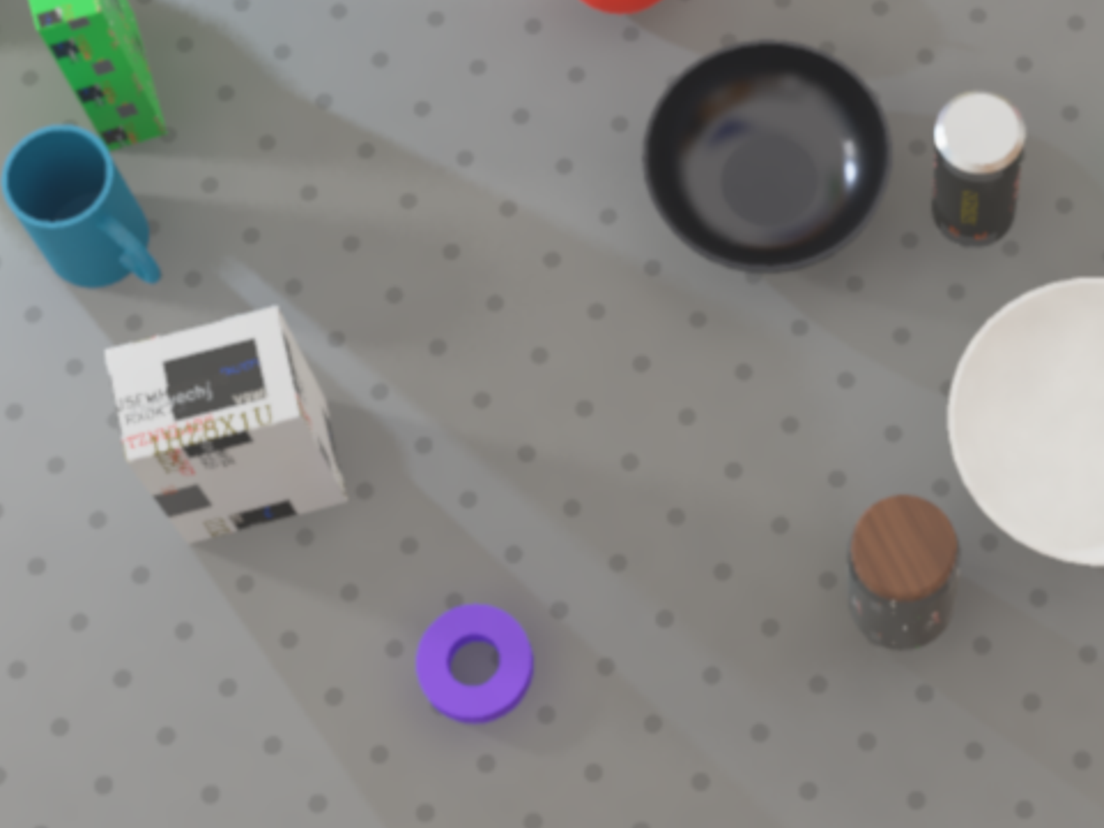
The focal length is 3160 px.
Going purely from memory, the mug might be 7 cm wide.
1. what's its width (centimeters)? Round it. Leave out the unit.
6
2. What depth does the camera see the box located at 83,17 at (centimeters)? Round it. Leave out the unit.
185
